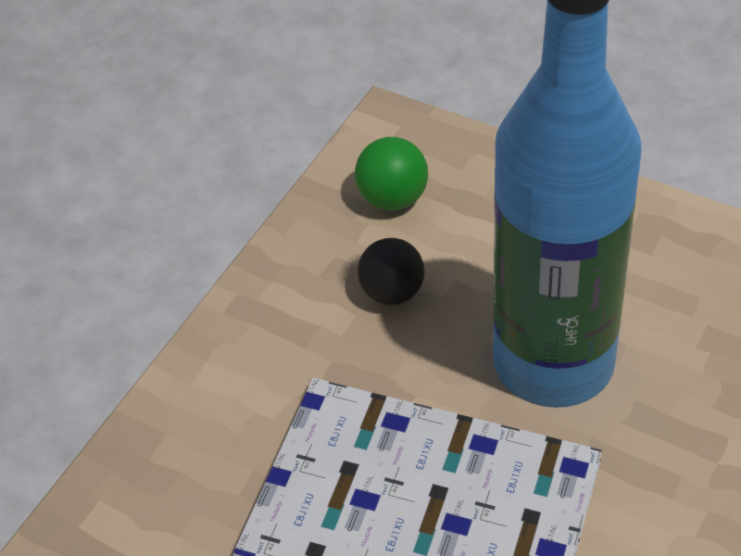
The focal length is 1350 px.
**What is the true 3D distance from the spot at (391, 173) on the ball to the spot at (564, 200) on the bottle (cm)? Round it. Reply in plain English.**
Looks like 23 cm.

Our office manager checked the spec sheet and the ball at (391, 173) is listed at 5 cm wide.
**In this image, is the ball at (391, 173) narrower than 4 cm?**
No

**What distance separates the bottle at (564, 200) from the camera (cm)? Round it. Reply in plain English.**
70 cm from the camera.

